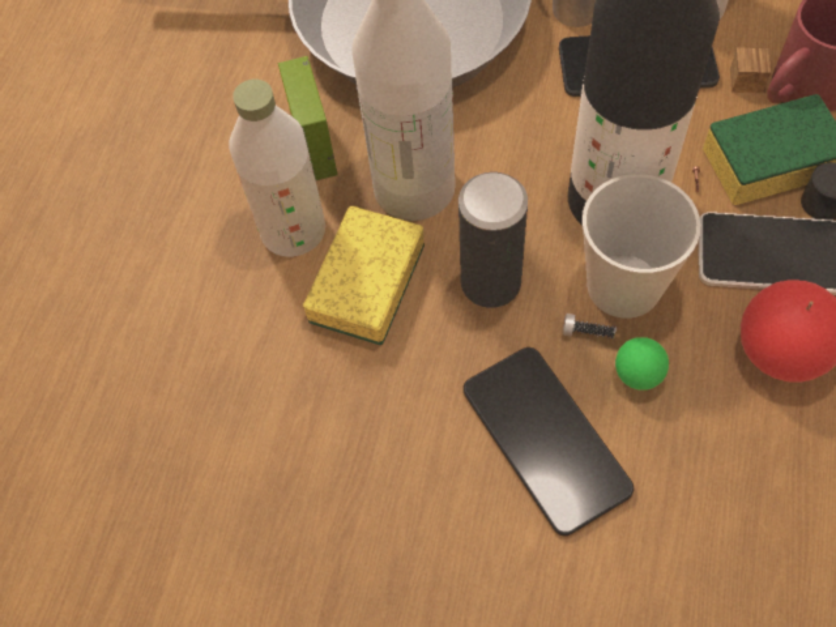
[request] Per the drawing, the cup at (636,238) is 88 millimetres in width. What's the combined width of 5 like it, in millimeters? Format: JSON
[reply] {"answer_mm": 440}
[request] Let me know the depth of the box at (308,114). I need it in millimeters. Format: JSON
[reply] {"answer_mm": 873}
